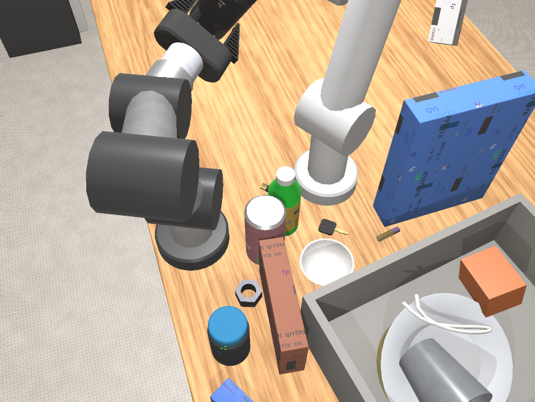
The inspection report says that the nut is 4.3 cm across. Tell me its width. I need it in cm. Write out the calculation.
Real size = 4.3 cm (from the question)
There's nothing to calculate: the width is 4.3 cm.
